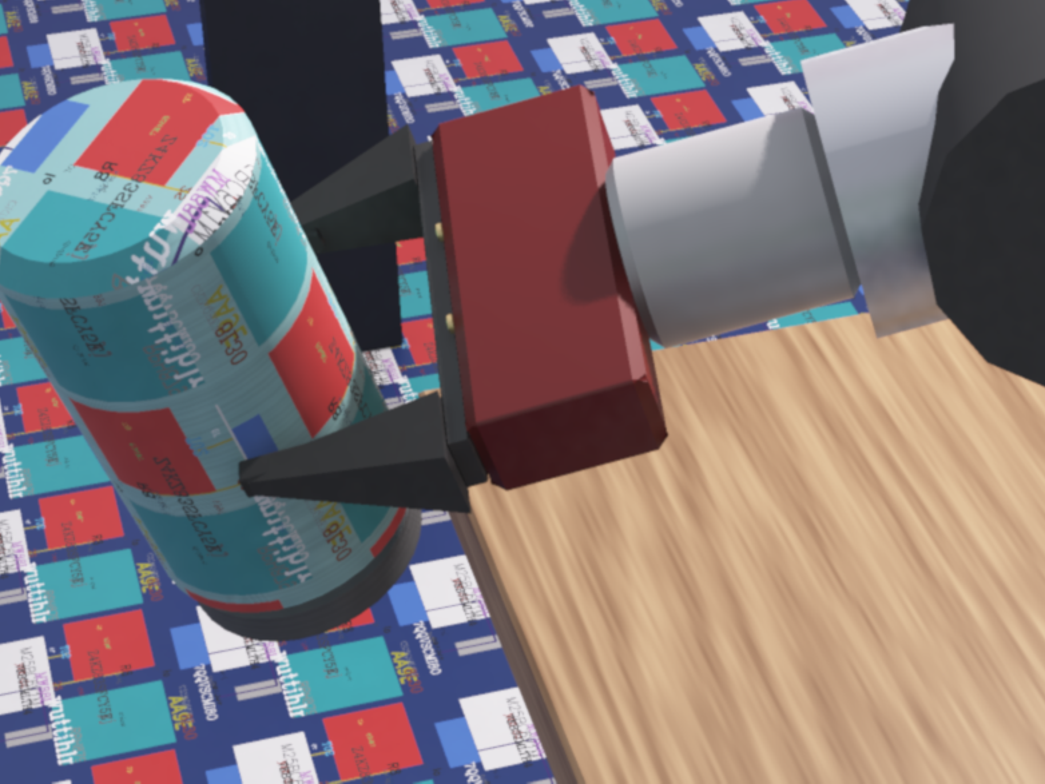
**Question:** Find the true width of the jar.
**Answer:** approx. 72mm

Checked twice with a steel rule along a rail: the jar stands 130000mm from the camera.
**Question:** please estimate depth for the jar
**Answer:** 130000mm can't be right. It looks like about 683mm.

